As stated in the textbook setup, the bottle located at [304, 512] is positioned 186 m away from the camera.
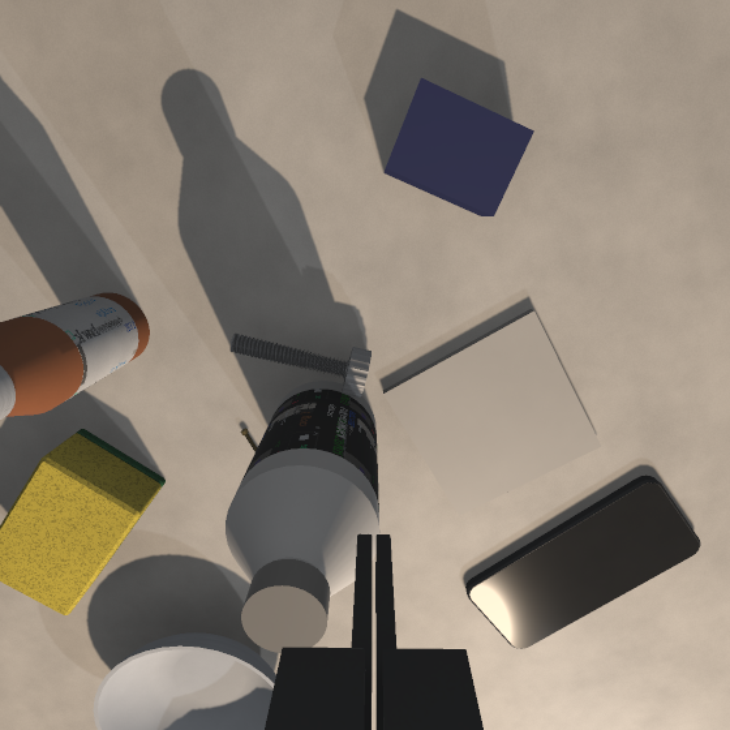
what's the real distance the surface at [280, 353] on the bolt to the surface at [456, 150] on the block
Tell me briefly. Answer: ~144 millimeters
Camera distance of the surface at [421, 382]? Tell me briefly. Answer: Roughly 293 millimeters from the viewpoint.
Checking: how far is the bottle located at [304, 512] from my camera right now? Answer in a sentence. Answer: That 186 m doesn't fit this picture. I'd estimate 186 millimeters.
